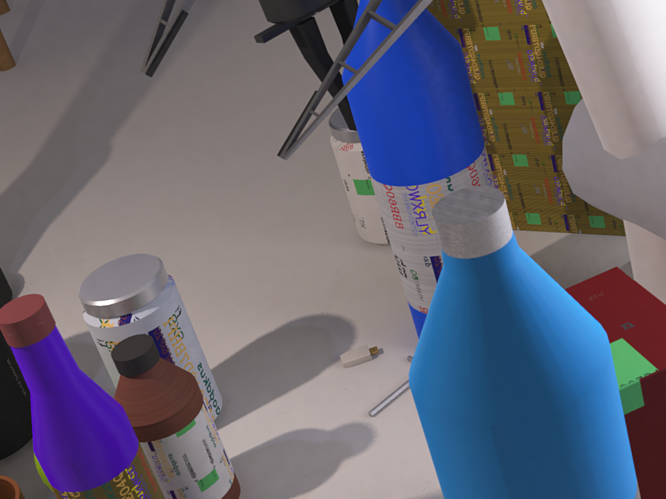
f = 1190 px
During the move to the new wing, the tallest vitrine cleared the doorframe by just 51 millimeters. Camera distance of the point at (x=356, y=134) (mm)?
1045
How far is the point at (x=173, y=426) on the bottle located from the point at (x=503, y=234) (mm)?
386
